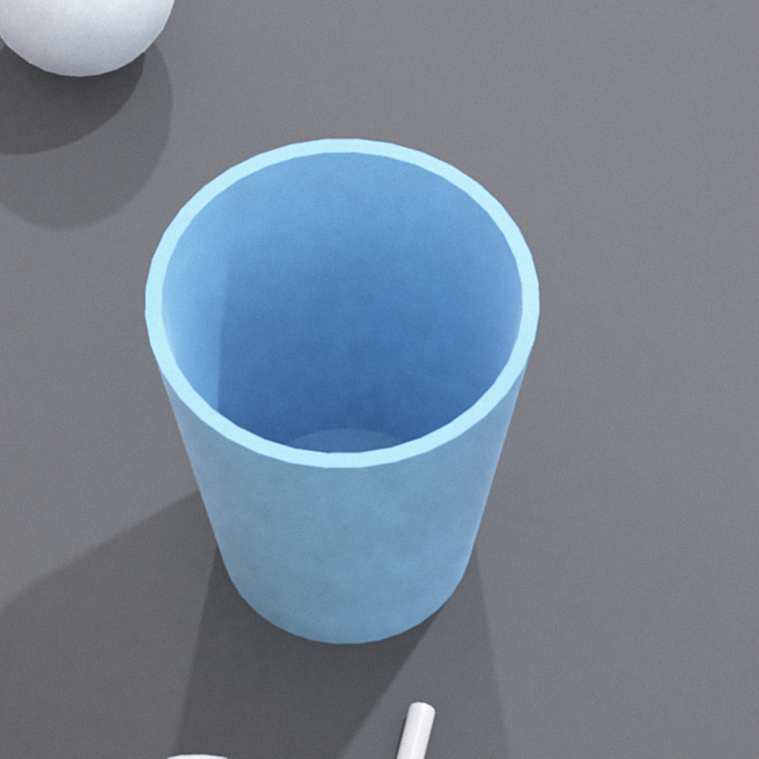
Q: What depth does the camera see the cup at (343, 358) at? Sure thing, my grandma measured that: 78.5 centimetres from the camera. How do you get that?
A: Distance = 78.5 cm, as given
So the depth is 78.5 cm.
